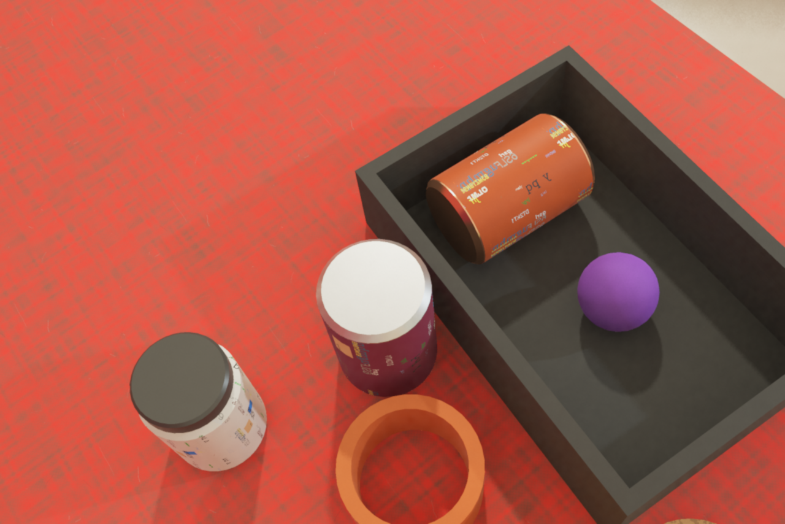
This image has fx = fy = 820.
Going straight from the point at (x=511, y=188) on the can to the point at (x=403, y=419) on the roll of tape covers 18.1 centimeters.
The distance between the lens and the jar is 50.3 centimeters.
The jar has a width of 6.5 centimeters.
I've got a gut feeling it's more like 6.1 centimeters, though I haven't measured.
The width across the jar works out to 6.5 centimeters.
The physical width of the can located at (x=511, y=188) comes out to 7.1 centimeters.
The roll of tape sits 56.6 centimeters from the camera.
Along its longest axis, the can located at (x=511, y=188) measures 12.5 centimeters.
